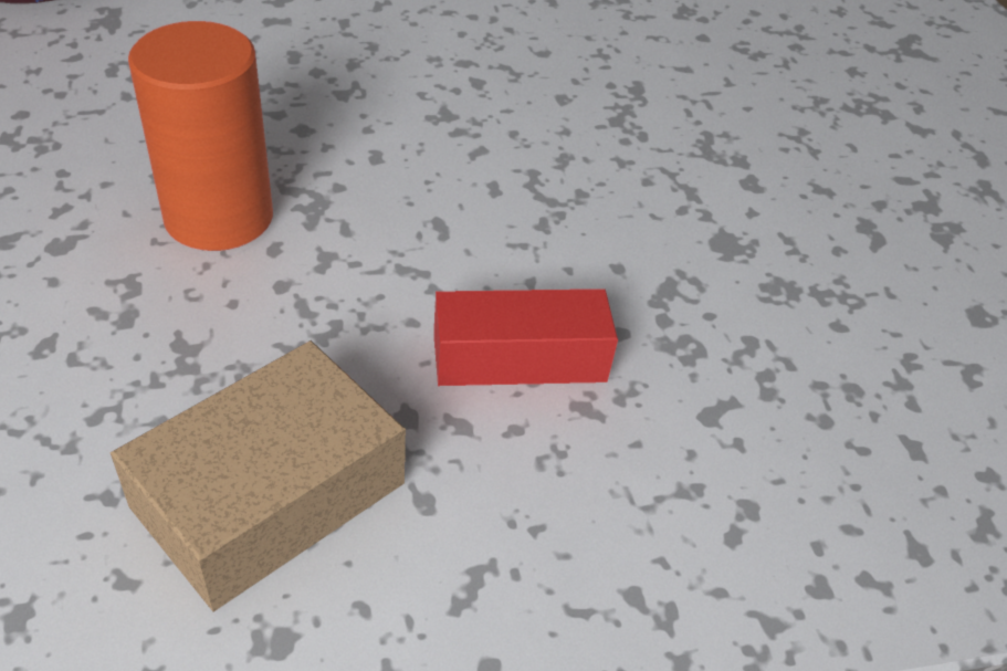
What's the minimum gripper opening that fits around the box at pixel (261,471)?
6.7 centimetres.
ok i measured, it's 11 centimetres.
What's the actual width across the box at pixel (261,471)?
11 centimetres.
